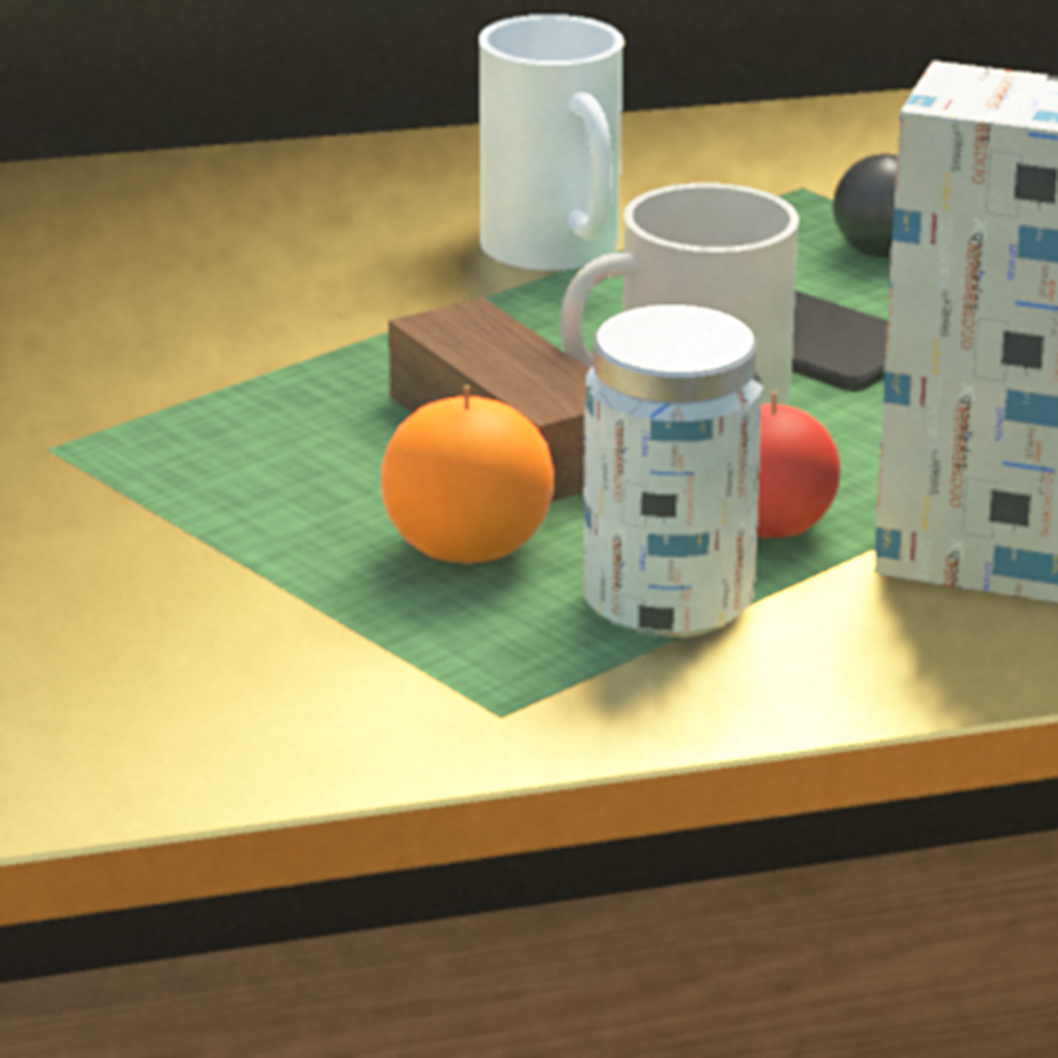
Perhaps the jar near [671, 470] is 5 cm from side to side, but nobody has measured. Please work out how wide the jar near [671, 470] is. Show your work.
Distance from the camera ≈ 135.6 cm
Endpoints: (584, 468), (756, 474)
Size in pixels = √((756 − 584)² + (474 − 468)²) = 172 px
Focal length ≈ 3330 px
Physical size = distance from the camera × size in pixels ÷ focal length = 135.6 × 172 ÷ 3330 = 7.0 cm
